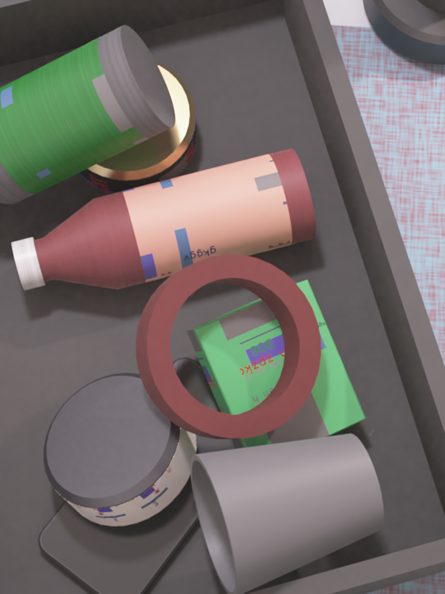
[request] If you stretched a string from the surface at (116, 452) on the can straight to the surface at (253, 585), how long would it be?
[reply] 111 mm
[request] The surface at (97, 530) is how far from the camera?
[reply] 804 mm
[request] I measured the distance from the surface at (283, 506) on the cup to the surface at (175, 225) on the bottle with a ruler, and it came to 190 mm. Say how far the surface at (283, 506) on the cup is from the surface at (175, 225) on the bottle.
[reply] 190 mm
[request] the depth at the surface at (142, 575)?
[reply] 796 mm
